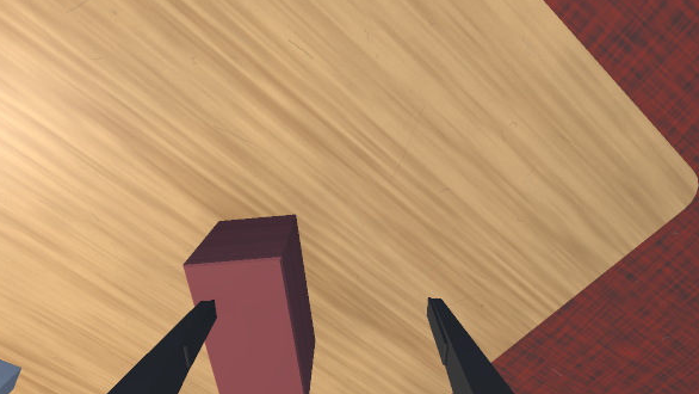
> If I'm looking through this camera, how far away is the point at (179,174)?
Approx. 16.1 cm.
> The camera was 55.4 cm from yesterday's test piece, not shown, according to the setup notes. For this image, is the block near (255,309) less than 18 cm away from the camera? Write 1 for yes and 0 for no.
1
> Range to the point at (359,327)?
Approx. 19.1 cm.
